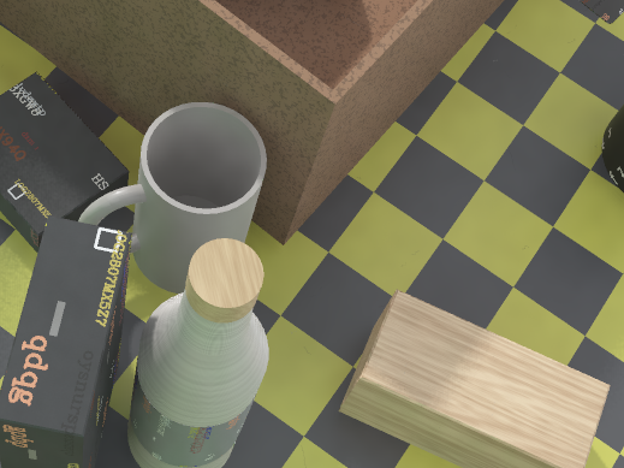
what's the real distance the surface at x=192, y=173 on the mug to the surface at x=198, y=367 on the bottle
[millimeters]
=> about 212 mm
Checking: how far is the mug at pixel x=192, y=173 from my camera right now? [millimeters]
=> about 747 mm
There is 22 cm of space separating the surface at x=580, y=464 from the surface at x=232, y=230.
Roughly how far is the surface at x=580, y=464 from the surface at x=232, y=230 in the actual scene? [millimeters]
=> 220 mm
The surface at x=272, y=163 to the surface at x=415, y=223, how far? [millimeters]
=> about 127 mm
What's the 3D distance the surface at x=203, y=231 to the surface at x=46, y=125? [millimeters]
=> about 140 mm
